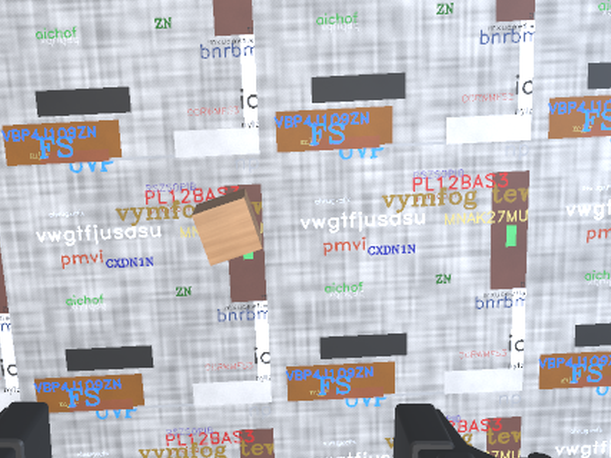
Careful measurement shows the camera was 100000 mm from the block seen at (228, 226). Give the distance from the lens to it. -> 100000 mm can't be right. It looks like about 415 mm.
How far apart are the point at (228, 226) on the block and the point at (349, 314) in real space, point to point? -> roughly 116 mm
